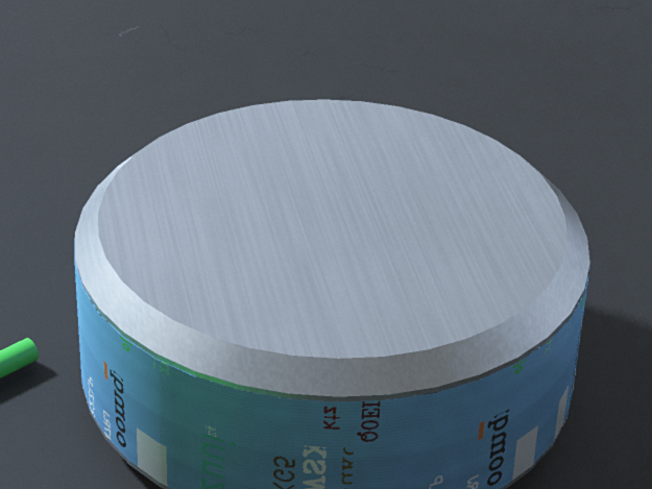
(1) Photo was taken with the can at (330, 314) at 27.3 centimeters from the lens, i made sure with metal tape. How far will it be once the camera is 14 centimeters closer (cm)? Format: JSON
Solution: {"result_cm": 13.3}
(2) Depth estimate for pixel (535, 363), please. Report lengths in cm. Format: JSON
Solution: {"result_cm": 27.7}
